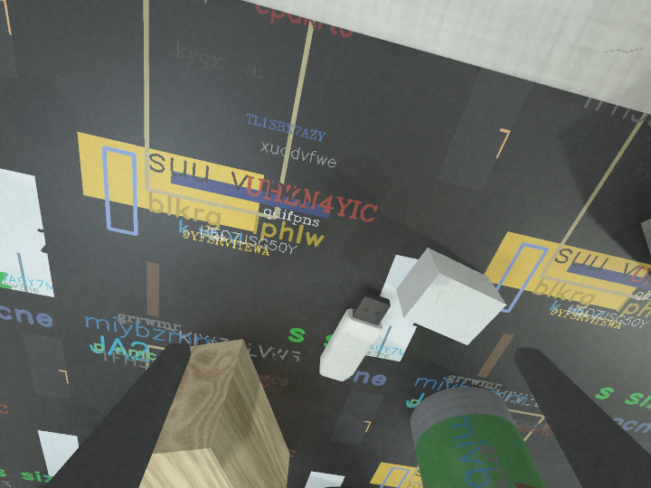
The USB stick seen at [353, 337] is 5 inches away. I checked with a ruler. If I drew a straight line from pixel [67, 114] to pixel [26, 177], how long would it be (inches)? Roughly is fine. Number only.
1
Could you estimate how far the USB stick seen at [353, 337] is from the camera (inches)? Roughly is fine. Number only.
5
